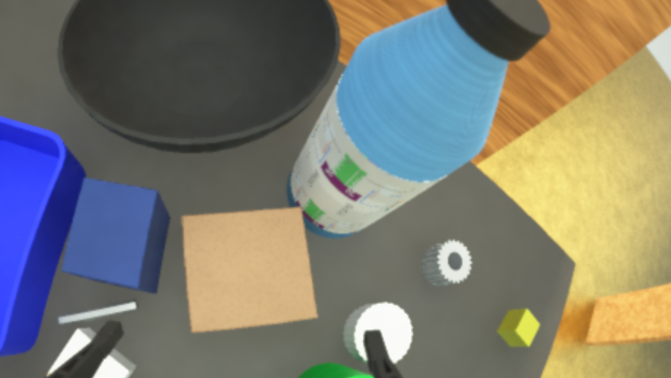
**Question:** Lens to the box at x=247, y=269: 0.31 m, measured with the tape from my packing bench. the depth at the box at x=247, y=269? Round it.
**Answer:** 0.31 m

